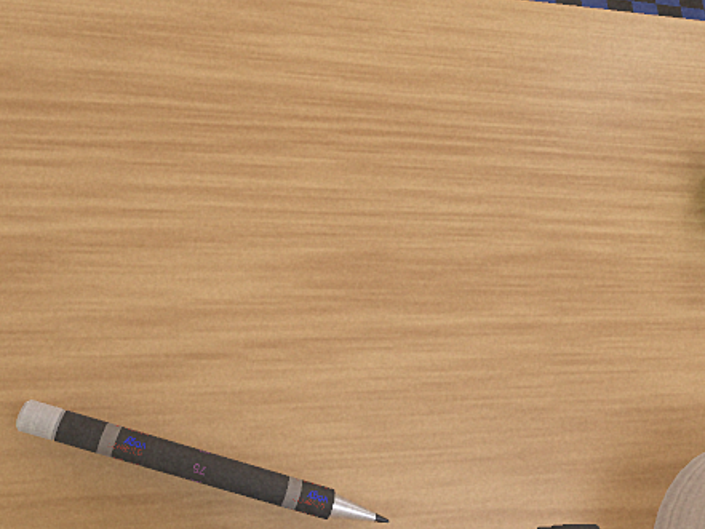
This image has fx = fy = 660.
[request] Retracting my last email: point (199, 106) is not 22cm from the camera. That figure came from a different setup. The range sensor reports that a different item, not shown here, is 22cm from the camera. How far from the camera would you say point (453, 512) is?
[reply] 22.5cm
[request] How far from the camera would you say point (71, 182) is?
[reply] 22.2cm
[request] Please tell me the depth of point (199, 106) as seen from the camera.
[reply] 24.1cm
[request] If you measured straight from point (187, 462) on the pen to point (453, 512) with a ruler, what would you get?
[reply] 9.2cm
